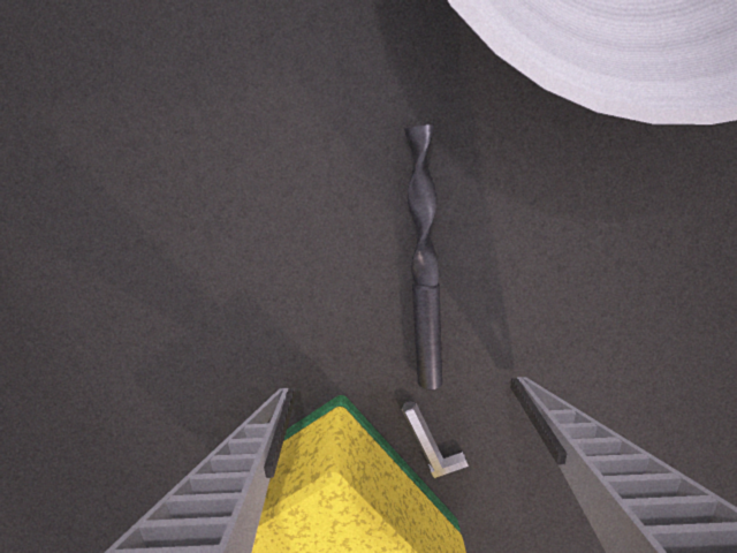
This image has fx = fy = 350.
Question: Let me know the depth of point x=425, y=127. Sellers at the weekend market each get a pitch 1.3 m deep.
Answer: 0.102 m

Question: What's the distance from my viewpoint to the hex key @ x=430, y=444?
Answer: 0.139 m

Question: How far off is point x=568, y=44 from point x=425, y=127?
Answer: 0.04 m

